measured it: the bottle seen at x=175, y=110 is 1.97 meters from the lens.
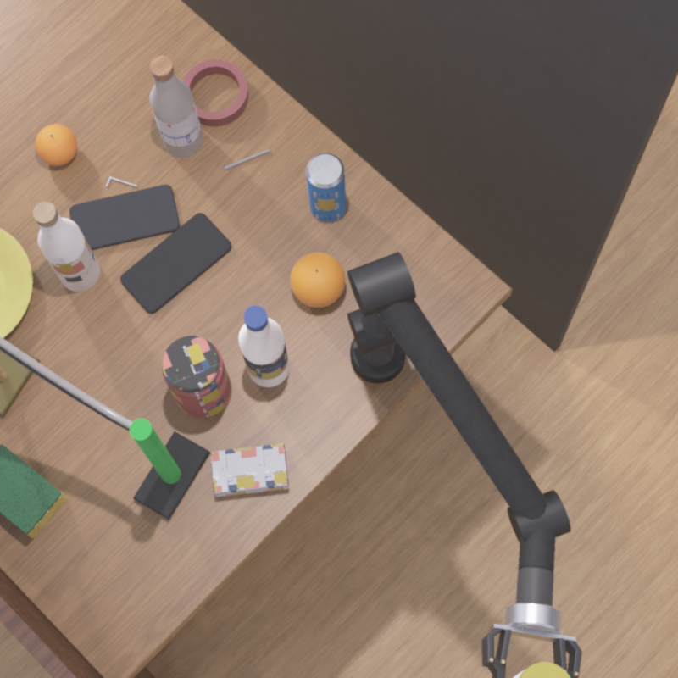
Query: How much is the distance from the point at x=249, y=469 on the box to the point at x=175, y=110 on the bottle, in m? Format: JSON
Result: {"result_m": 0.51}
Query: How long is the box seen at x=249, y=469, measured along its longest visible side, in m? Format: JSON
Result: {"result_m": 0.1}
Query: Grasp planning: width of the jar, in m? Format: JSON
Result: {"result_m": 0.08}
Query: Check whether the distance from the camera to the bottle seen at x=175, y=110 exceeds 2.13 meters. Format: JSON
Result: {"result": false}
